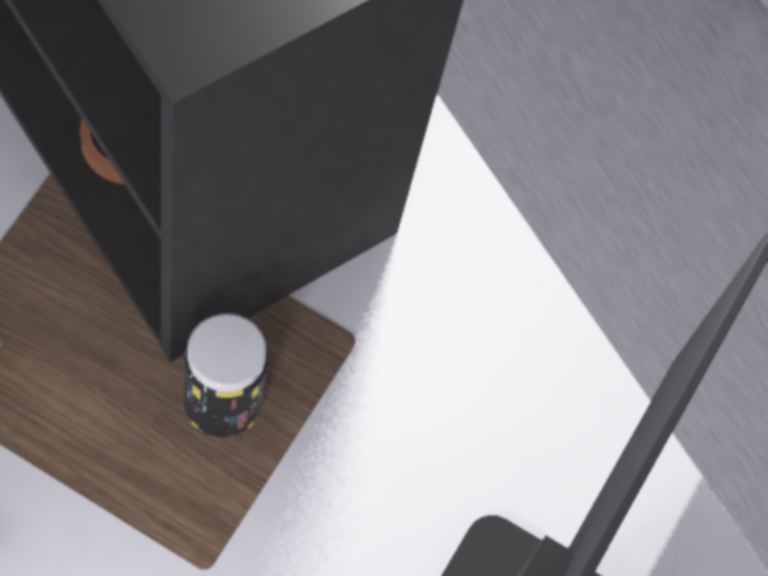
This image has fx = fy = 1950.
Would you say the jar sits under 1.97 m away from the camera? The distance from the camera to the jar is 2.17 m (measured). No
